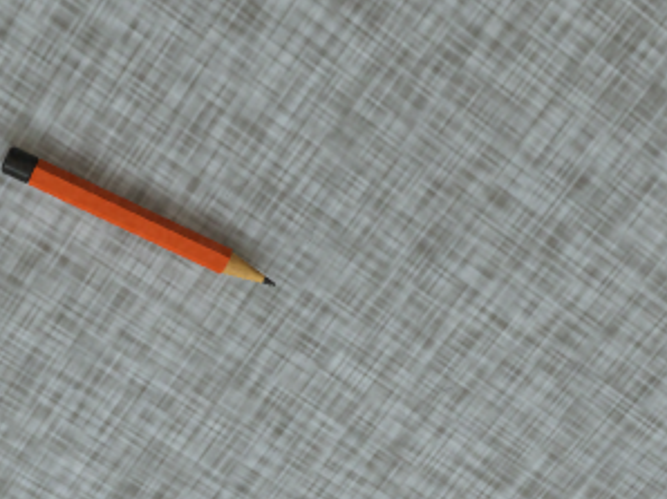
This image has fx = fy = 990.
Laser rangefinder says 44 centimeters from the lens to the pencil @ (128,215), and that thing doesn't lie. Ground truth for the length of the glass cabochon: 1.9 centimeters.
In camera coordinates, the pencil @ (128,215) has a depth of 44 centimeters.
